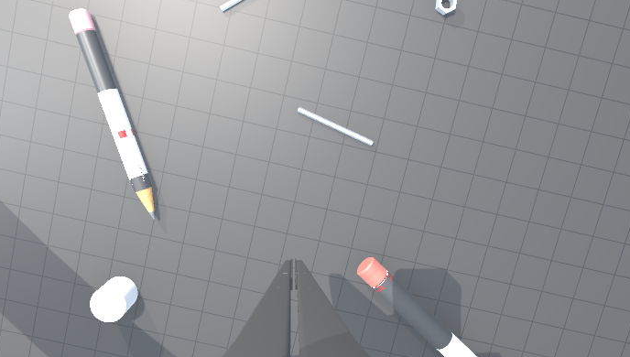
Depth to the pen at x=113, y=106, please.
22.3 cm.
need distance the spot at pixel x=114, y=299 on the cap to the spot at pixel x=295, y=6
19.4 cm.
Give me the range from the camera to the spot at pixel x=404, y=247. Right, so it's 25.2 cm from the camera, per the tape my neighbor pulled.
25.2 cm.
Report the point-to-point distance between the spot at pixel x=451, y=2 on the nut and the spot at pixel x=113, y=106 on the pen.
19.6 cm.
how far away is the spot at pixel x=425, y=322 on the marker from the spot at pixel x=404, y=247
4.4 cm.
